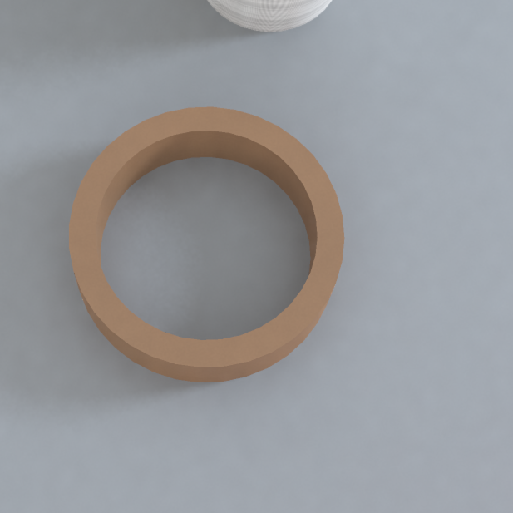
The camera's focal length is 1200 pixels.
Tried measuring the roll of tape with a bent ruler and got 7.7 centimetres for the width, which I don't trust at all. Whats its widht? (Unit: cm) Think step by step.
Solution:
Depth ≈ 40.8 cm
Opposite edges: (69, 244), (343, 244)
Apparent span = 343 − 69 = 274 px
Actual span = depth × apparent span ÷ focal length = 40.8 × 274 ÷ 1200 = 9.3 cm
